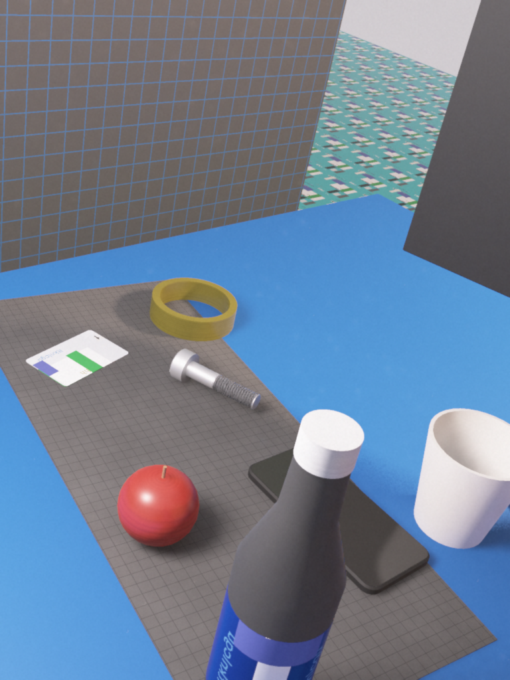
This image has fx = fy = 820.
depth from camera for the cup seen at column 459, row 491 0.629 m
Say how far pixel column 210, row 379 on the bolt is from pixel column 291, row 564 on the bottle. 0.378 m
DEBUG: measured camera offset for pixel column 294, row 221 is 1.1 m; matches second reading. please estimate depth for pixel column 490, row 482 0.579 m
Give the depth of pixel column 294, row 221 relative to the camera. 1.1 m
